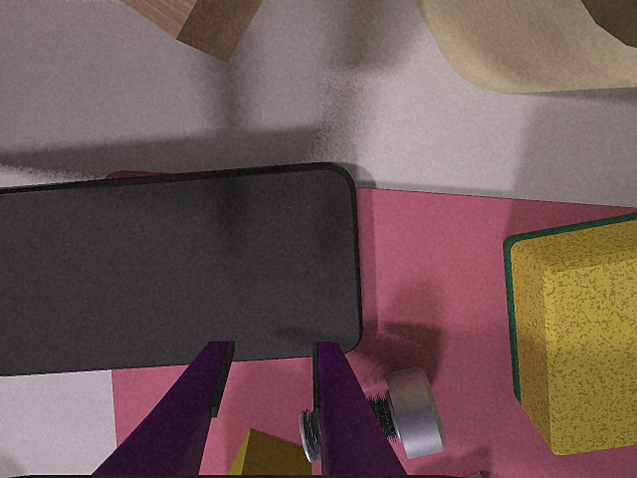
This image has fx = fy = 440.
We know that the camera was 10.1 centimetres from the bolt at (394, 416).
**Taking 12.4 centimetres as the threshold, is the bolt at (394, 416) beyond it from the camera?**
No

